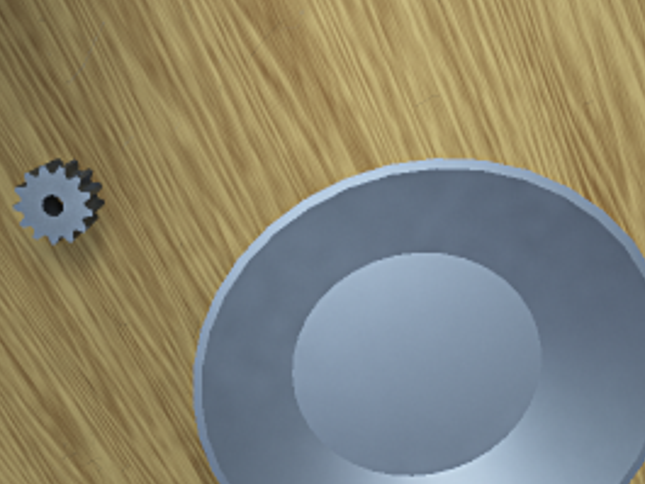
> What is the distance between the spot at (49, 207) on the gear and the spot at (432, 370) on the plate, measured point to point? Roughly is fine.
approx 6 inches
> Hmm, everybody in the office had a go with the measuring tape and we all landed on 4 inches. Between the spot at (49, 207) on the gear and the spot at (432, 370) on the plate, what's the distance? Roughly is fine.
I'll go with the given 4 inches.
